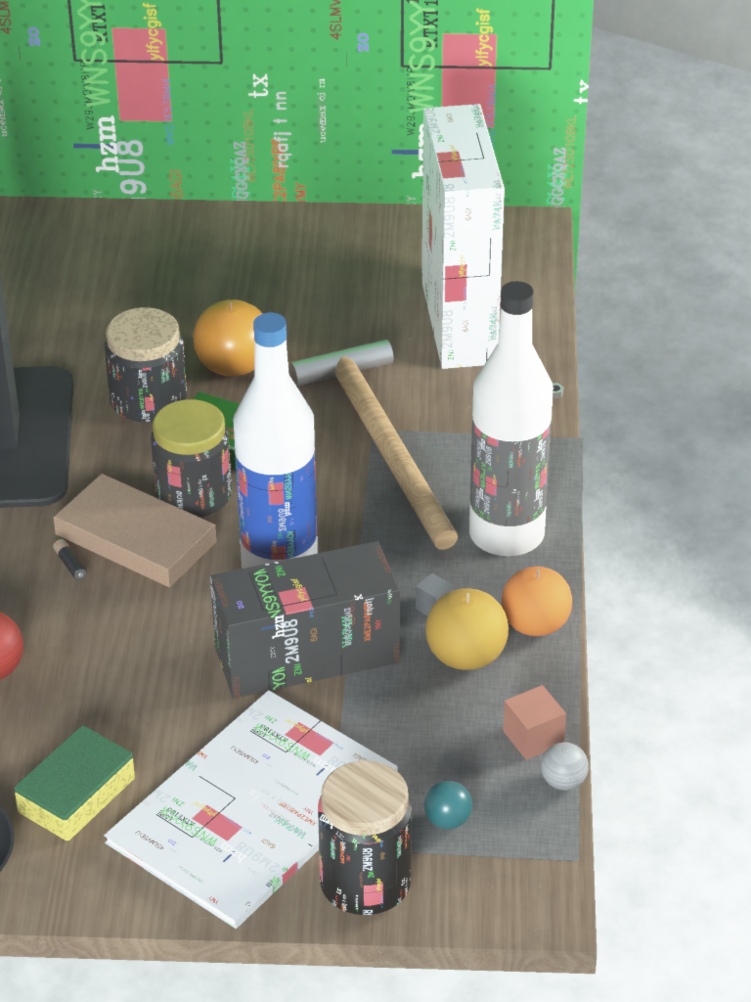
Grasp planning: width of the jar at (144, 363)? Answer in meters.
0.08 m

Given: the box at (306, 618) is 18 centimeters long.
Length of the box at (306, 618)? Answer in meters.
0.18 m

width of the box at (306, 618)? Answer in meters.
0.12 m

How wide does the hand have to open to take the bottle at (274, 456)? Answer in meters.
0.07 m

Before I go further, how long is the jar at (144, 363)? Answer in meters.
0.12 m

